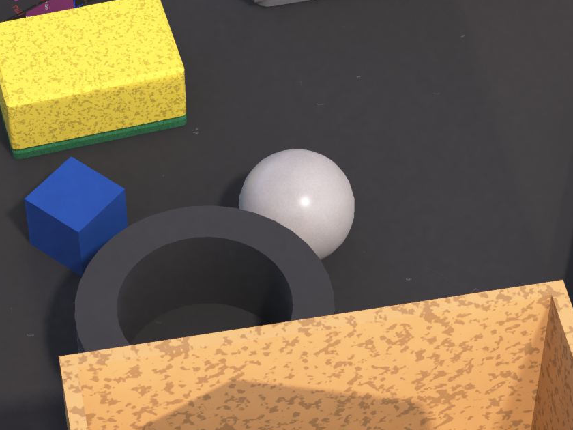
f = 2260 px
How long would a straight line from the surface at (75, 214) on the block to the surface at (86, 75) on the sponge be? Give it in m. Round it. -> 0.08
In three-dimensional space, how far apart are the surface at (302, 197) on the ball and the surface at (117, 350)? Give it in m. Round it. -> 0.17
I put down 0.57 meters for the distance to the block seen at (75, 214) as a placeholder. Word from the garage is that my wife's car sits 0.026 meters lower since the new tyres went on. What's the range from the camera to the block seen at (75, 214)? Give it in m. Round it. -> 1.02
